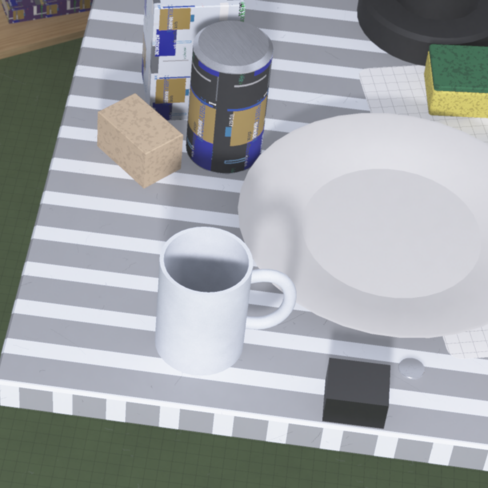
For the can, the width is 0.06 m.
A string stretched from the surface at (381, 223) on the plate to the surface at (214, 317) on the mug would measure 0.23 m.
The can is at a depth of 1.38 m.
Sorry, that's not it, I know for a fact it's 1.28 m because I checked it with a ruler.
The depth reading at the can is 1.28 m.
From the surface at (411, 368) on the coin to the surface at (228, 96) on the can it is 0.25 m.
